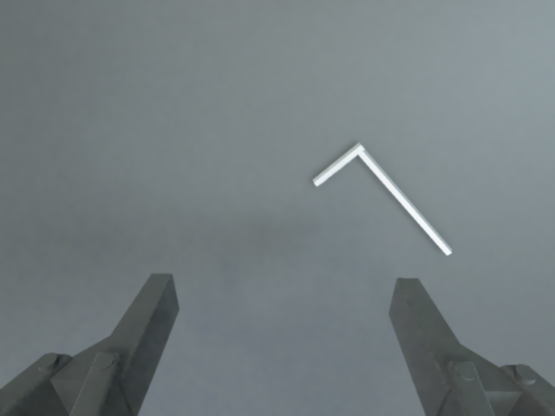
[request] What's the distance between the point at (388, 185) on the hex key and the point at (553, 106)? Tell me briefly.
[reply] ~0.073 m
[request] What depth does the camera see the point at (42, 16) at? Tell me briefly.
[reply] 0.148 m or so.
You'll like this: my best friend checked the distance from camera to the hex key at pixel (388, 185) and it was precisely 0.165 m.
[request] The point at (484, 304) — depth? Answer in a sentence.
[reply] It's 0.196 m away.
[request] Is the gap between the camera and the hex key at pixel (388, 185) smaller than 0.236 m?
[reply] Yes.
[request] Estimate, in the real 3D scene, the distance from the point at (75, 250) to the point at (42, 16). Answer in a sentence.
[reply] It comes to 0.144 m.
